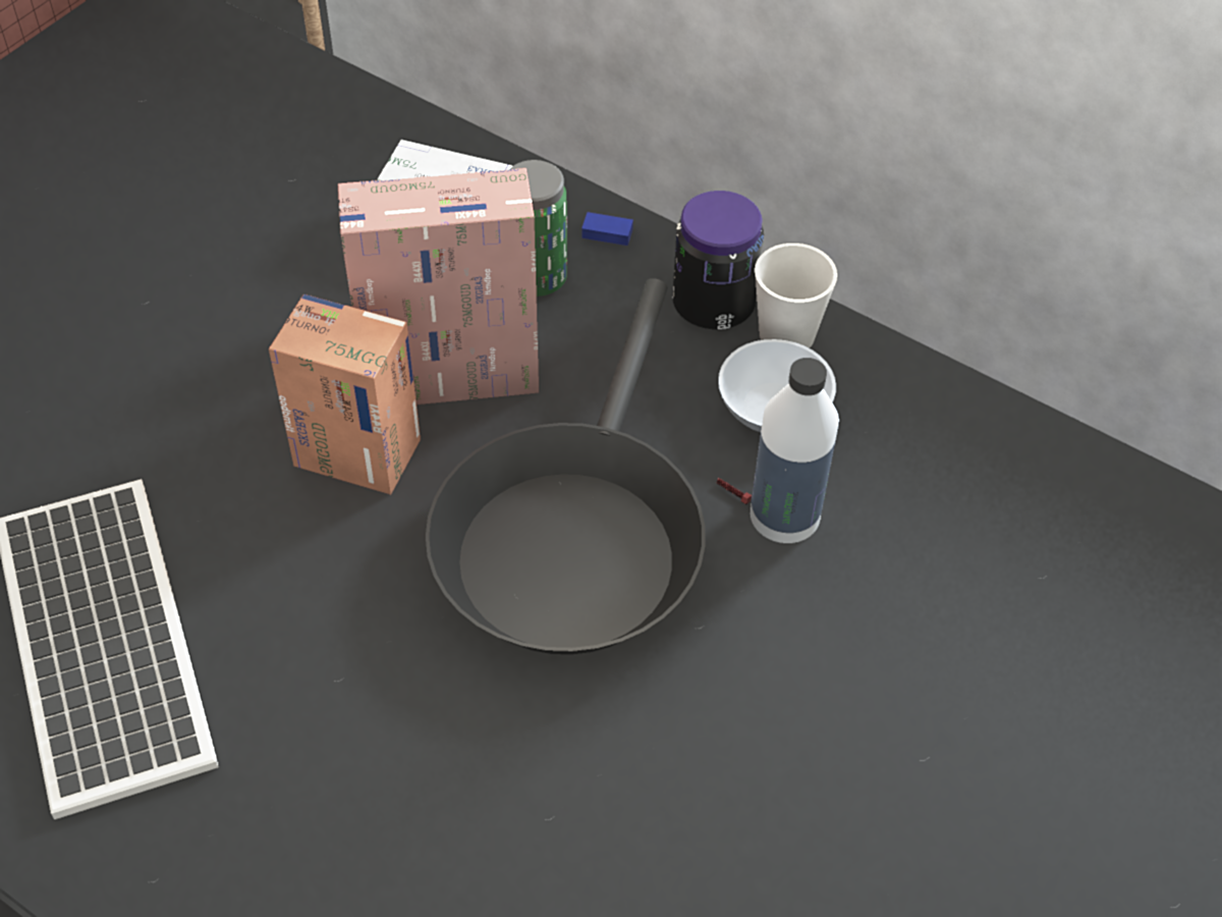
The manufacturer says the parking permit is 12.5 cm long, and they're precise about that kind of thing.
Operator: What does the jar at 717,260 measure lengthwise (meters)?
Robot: ~0.13m
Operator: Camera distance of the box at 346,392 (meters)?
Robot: ~1.43m
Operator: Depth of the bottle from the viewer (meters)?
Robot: ~1.4m
